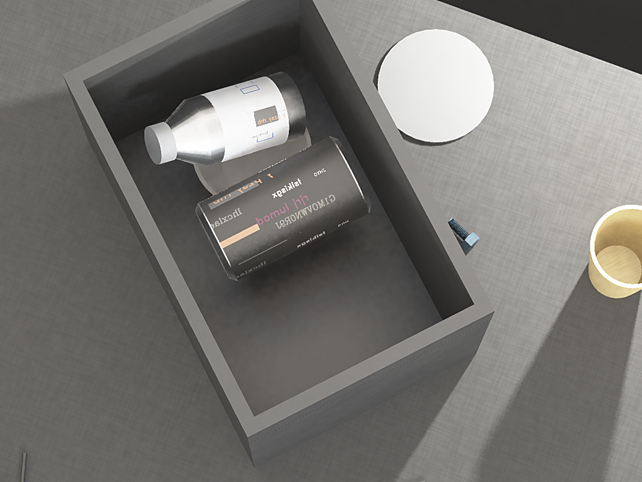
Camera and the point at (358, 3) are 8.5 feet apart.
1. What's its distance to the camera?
8.5 feet
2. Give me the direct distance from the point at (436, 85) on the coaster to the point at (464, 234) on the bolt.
0.5 feet
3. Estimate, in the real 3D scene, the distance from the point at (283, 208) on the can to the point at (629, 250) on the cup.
1.3 feet
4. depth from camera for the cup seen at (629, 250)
8.3 feet
